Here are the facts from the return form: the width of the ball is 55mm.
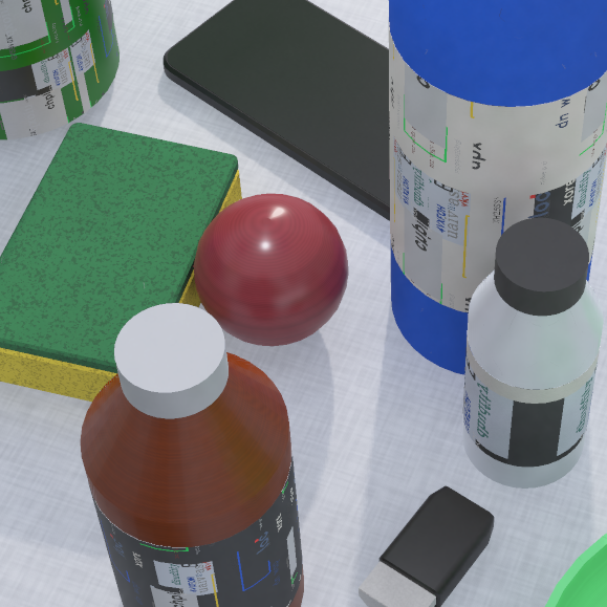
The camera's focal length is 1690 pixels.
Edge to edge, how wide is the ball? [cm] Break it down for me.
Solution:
True size ≈ 5.5 cm (given)
Answer: 5.5 cm
